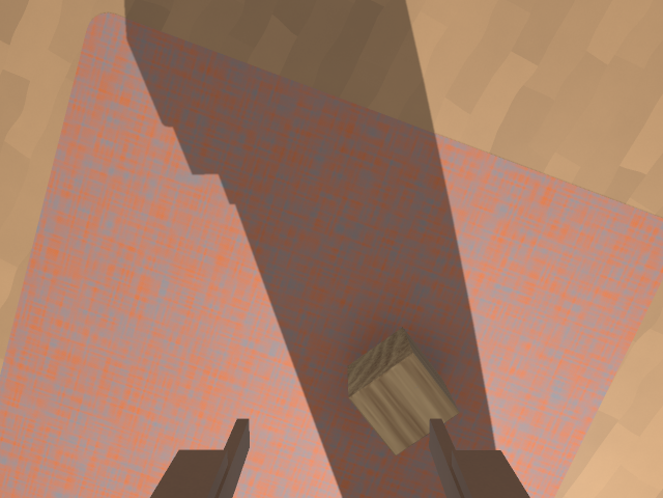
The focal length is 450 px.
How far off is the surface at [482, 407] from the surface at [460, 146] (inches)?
6.3 inches
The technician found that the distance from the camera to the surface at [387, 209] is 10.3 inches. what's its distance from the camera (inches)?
10.3 inches
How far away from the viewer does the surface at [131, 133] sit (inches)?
10.1 inches
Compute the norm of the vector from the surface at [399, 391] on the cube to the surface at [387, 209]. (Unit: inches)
4 inches
